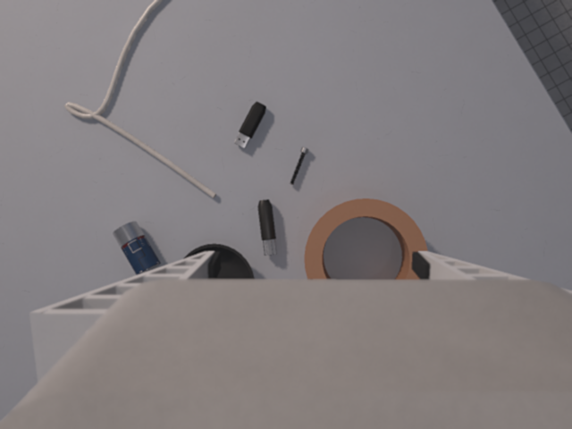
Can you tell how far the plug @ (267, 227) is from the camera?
The depth is 444mm.

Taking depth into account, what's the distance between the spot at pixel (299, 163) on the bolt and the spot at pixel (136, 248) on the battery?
About 181mm apart.

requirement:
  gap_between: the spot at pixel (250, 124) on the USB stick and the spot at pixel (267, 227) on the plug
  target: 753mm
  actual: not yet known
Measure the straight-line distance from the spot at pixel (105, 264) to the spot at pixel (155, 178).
Roughly 103mm.

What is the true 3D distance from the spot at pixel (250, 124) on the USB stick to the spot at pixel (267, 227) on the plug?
Approximately 103mm.

